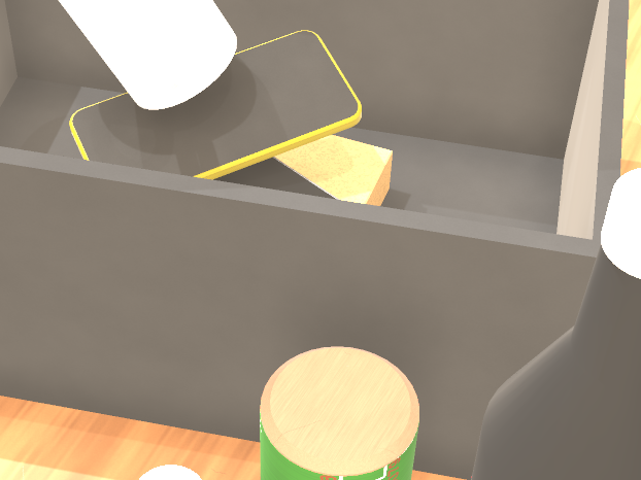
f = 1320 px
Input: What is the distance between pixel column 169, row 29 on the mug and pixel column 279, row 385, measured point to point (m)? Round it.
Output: about 0.23 metres
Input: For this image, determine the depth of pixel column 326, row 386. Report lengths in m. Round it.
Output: about 0.55 metres
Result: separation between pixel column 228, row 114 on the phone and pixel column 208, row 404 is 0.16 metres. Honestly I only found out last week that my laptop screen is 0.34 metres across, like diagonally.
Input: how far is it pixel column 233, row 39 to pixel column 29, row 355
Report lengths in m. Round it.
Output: about 0.19 metres
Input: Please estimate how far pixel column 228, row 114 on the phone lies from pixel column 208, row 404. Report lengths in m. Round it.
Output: 0.16 metres
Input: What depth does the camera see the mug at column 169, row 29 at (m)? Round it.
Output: about 0.65 metres
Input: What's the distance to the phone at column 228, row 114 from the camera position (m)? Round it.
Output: about 0.7 metres
